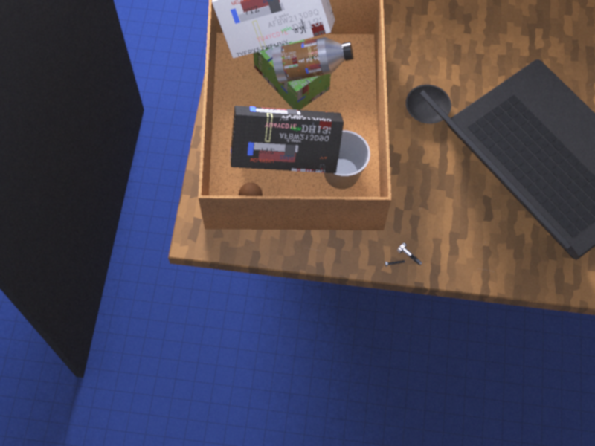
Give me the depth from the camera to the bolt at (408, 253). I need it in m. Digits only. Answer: 1.5
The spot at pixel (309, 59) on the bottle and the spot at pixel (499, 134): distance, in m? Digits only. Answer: 0.4
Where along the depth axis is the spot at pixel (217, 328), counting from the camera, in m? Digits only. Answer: 2.4
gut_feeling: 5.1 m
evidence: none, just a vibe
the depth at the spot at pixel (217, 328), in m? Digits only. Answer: 2.4
